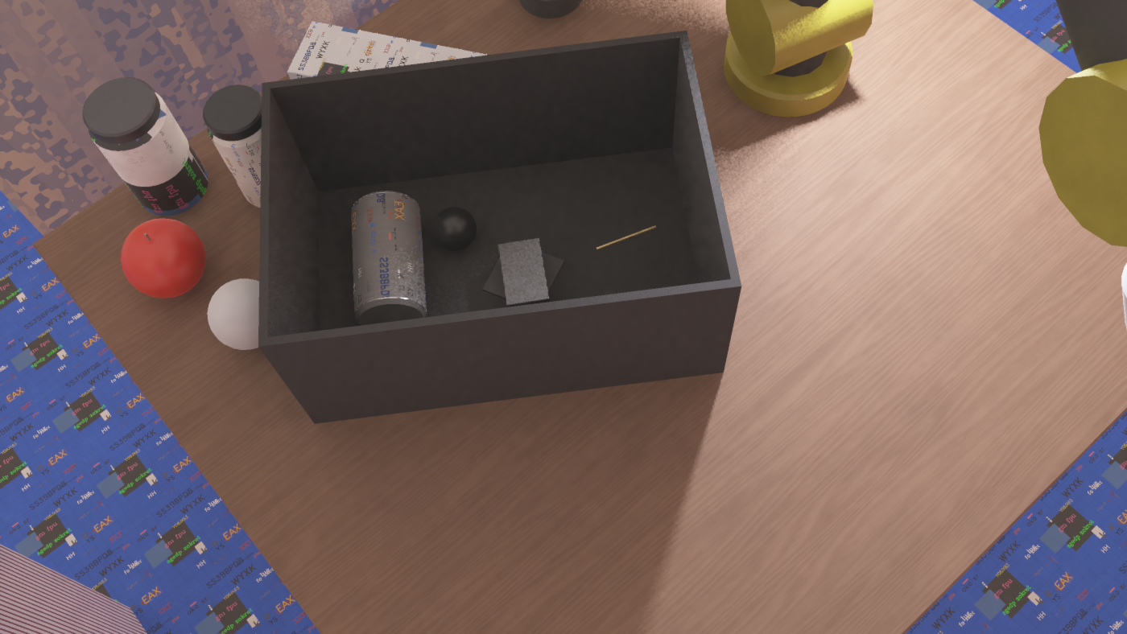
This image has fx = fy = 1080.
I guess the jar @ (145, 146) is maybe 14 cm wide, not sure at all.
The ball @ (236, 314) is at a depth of 97.4 cm.
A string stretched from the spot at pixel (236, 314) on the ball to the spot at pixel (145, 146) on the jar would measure 18.2 cm.
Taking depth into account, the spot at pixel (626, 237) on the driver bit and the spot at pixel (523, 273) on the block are 11.5 cm apart.
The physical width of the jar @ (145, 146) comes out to 7.2 cm.
